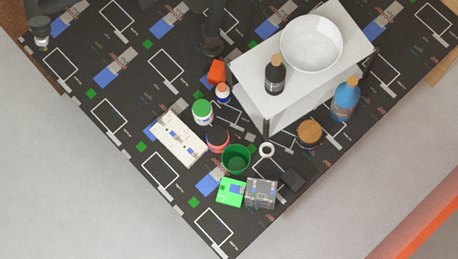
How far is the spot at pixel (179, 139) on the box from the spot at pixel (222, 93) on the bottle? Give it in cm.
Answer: ~21 cm
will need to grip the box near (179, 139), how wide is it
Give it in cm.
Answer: ~10 cm
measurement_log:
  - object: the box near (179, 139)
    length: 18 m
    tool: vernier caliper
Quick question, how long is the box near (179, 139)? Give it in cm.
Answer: I think there's been a mix-up: it looks like 18 cm, not 18 m.
